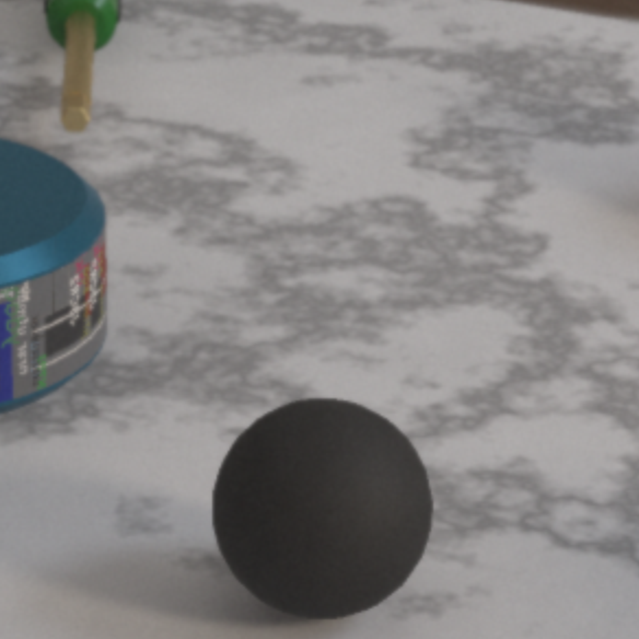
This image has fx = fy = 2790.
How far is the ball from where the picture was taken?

0.481 m

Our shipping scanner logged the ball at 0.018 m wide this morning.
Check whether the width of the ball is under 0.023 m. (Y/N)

Y

